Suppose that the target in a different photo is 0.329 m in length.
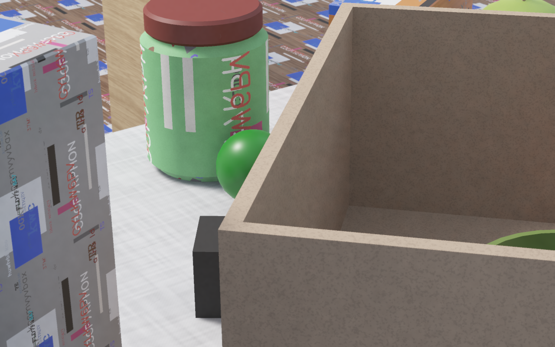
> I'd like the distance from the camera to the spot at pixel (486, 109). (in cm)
Close to 59.6 cm.
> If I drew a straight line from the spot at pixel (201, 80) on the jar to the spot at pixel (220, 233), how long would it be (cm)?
I'd say 28.5 cm.
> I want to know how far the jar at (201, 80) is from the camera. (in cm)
Looks like 64 cm.
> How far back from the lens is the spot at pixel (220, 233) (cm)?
36.6 cm.
